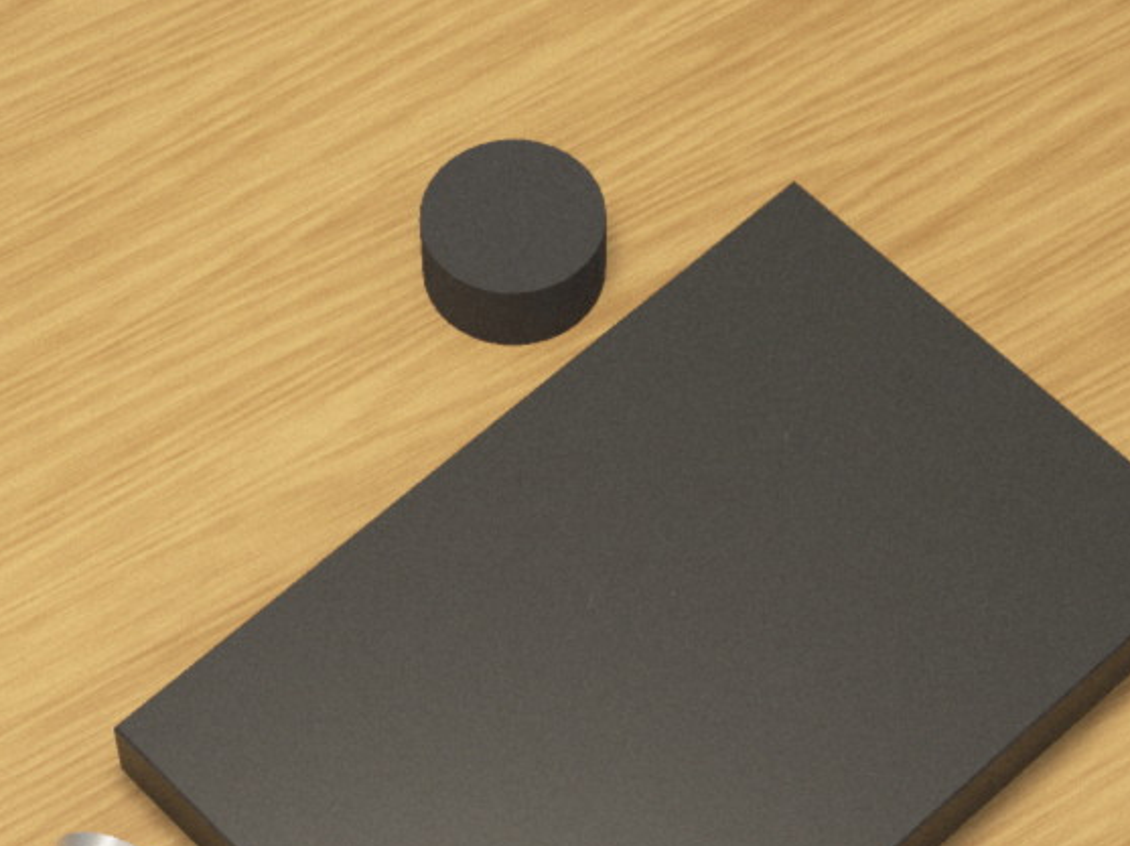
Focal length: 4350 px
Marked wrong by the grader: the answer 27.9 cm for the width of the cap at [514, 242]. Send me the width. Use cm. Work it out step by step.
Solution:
Depth ≈ 120.4 cm
Edges: (420, 242), (605, 242)
Size in the image = 605 - 420 = 185 px
Real size = depth * size in the image / focal length = 120.4 * 185 / 4350 = 5.1 cm
